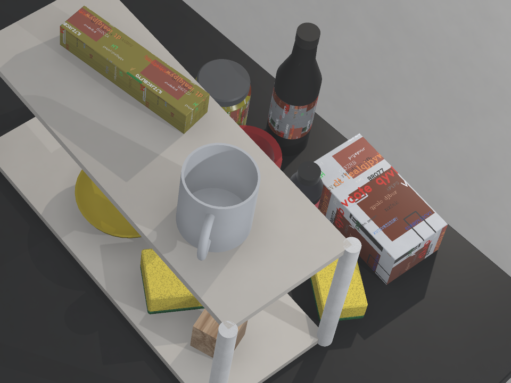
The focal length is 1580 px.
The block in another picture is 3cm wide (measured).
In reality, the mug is 9cm wide.
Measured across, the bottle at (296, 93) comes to 6cm.
